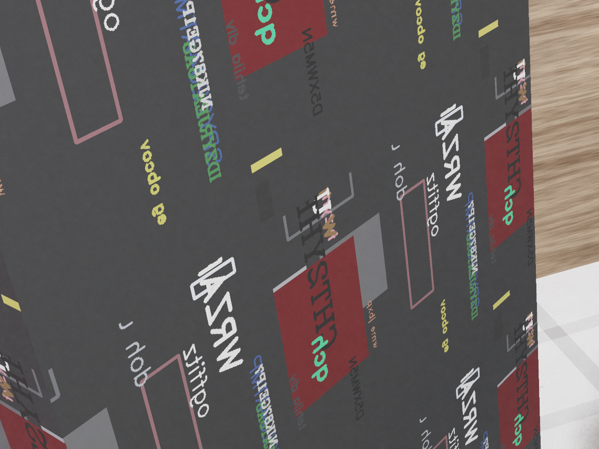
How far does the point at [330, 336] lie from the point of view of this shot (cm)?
27.1 cm

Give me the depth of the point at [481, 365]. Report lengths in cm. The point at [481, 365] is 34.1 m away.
Roughly 34.1 cm. The 34.1 m figure must have the wrong number or unit.

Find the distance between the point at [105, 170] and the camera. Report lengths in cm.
20.1 cm

